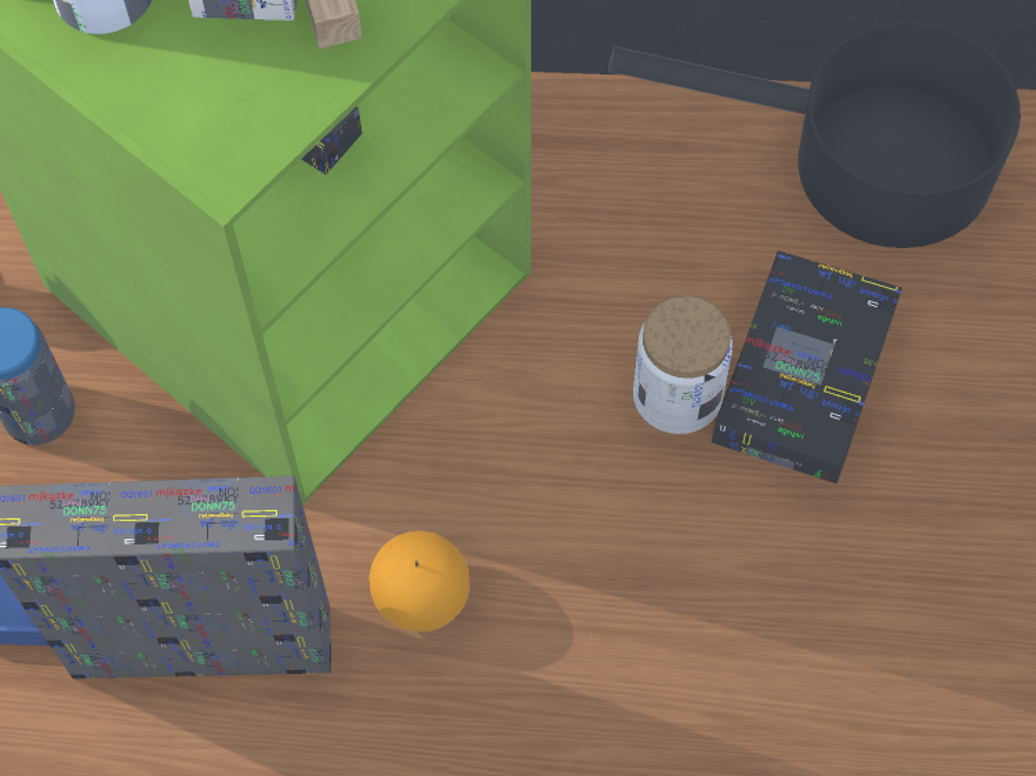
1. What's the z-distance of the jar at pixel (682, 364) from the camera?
around 1.57 metres
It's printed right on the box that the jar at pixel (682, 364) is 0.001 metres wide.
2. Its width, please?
That 0.001 metres doesn't fit this picture. I'd estimate 0.07 metres.
